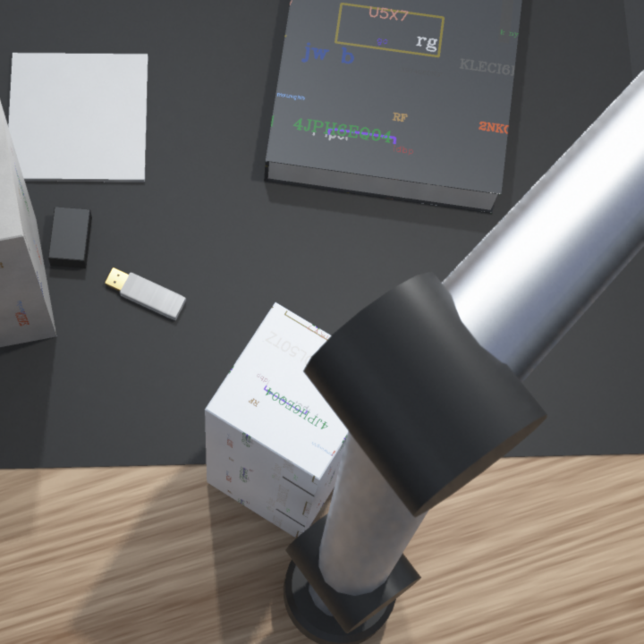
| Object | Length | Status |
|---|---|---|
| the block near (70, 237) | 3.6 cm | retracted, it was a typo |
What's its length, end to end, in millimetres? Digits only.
39
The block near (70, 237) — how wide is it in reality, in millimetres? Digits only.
25
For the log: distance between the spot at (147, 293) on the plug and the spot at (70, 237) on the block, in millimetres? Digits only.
63
